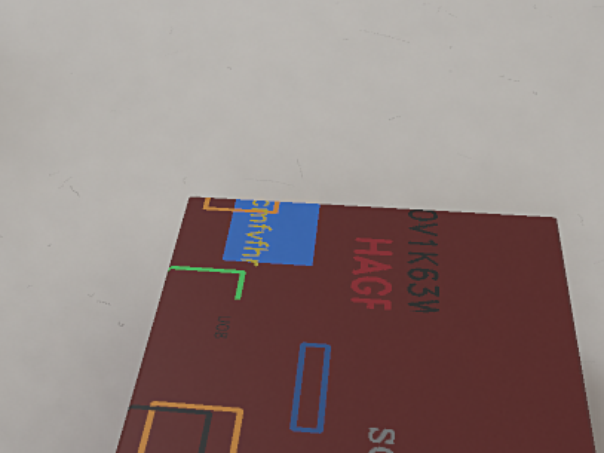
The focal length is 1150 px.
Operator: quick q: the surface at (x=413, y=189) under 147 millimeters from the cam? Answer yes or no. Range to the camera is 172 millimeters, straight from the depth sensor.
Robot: no
